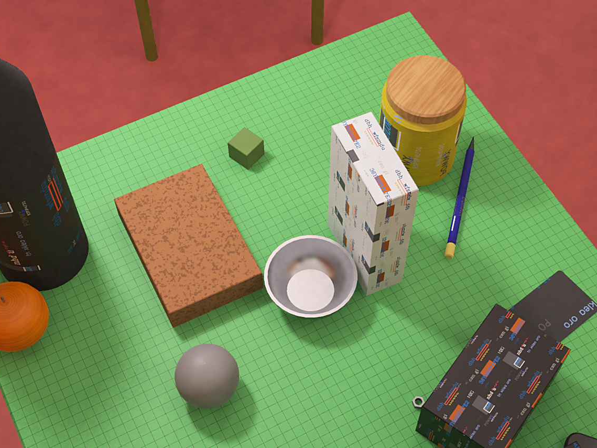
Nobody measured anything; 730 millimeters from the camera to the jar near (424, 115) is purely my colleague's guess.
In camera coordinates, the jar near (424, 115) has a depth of 902 millimeters.
